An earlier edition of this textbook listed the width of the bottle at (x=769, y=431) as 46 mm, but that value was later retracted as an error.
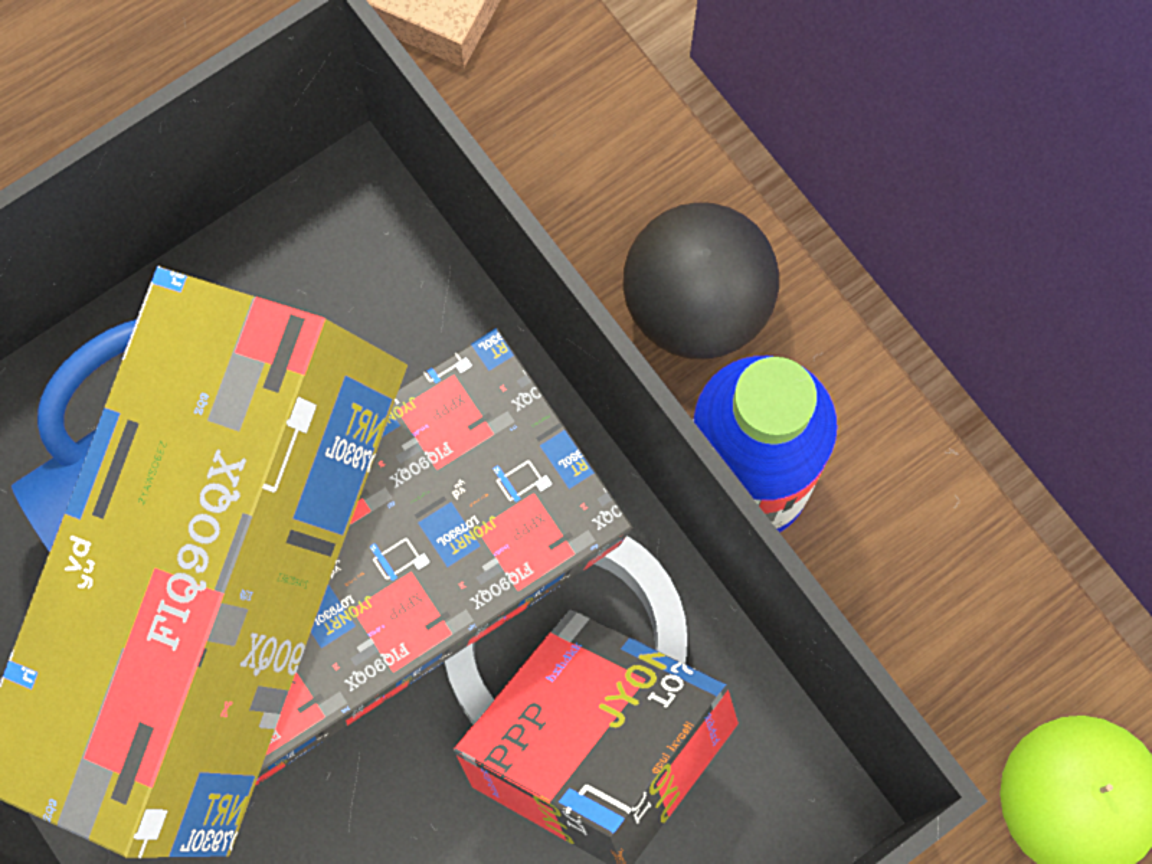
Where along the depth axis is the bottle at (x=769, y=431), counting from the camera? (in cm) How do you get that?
Actual size ≈ 4.8 cm
Opposite edges: (730, 467), (827, 392)
Size in the image = √((827 - 730)² + (467 - 392)²) = 123 px
Focal length ≈ 1910 px
Depth = focal length · actual size / size in the image = 1910 · 4.8 / 123 = 74.5 cm
